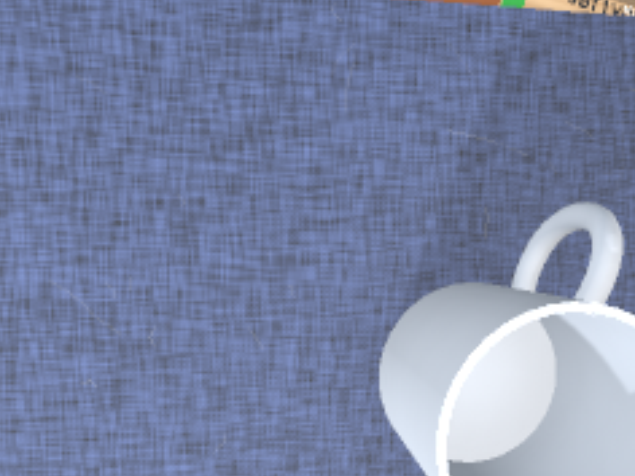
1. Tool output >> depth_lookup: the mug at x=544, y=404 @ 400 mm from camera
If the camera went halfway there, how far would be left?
It works out to 200 mm.
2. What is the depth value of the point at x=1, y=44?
It's 388 mm away.
